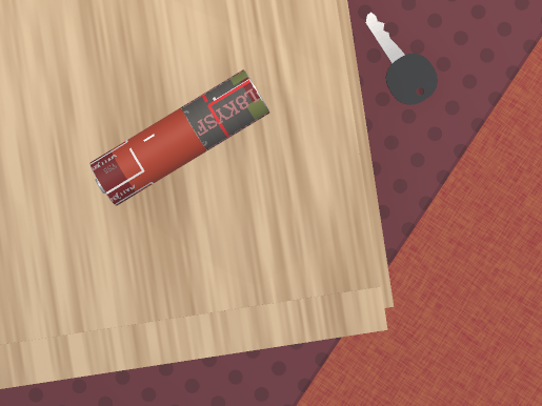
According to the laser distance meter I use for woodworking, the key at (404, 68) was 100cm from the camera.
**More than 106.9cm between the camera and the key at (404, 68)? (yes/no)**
no

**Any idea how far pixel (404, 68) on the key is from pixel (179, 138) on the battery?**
about 32.9cm

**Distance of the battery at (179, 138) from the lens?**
about 68.7cm

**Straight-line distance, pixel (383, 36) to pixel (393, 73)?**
about 1.8cm

